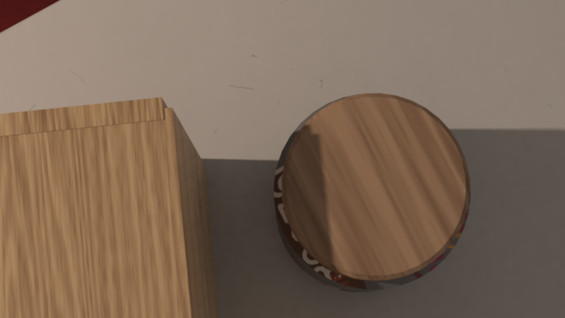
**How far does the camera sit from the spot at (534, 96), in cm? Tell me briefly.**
Looks like 57.4 centimeters.

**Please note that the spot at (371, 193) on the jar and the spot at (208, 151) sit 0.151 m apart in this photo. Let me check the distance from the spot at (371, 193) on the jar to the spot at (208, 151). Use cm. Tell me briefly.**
I get 15.1 centimeters.

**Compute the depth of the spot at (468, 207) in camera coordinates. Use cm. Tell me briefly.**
Depth: 49.5 centimeters.

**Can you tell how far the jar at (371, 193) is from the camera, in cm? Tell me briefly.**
It's 47.5 centimeters away.

